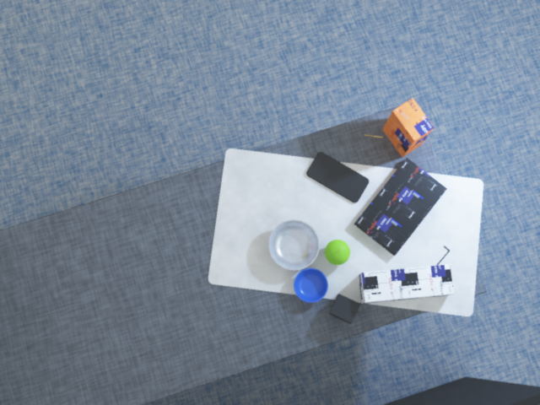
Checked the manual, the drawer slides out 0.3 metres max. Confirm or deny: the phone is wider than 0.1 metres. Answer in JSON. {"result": false}
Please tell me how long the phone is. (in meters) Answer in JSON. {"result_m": 0.15}
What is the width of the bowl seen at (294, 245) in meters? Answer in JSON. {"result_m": 0.13}
